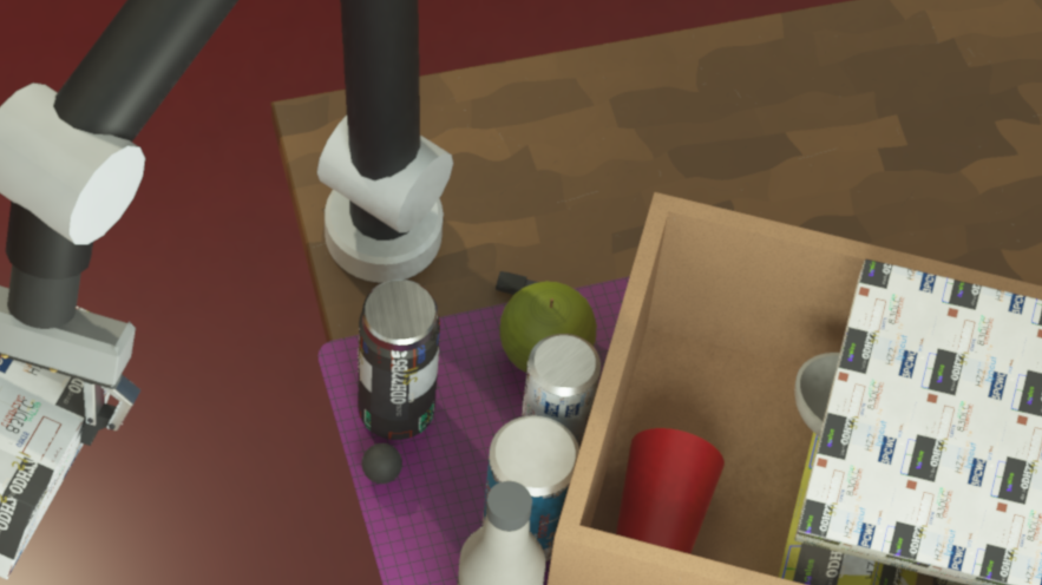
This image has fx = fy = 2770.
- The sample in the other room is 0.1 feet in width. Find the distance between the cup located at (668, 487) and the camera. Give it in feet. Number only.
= 6.7
